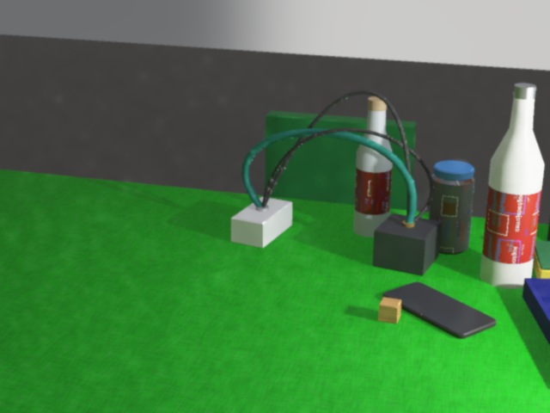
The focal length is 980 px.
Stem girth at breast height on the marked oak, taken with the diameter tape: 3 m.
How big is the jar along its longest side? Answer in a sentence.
Along its longest axis, the jar measures 0.15 m.

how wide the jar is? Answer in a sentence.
The span of the jar from edge to edge is 0.07 m.

